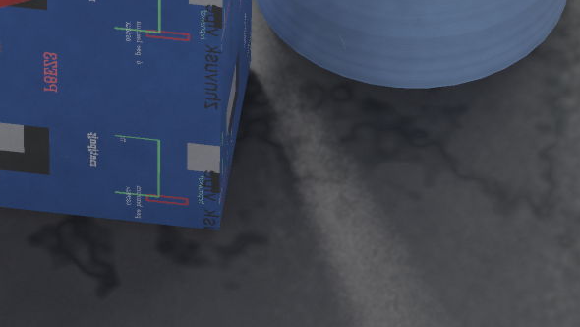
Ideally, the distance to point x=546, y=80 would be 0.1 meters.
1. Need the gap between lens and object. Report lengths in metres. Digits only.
1.3
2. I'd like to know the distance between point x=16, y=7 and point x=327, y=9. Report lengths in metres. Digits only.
0.1
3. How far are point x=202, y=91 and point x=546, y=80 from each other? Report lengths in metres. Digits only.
0.1
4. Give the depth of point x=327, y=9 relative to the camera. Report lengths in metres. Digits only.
1.3
